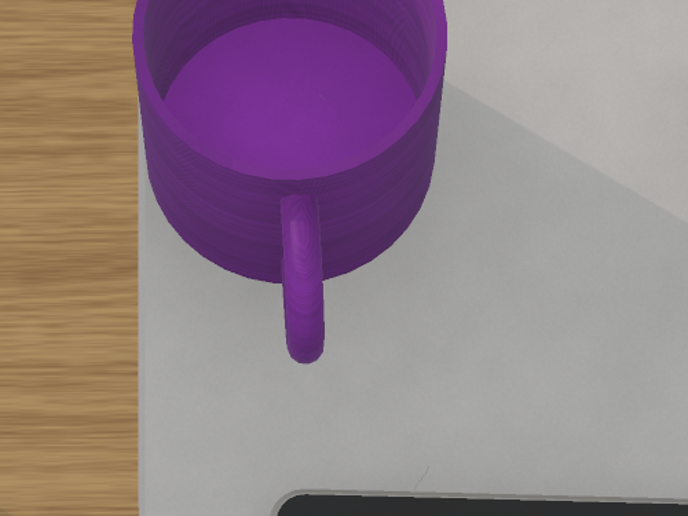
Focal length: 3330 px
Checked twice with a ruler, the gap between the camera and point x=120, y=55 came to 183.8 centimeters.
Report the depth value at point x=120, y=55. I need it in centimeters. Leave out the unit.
183.8
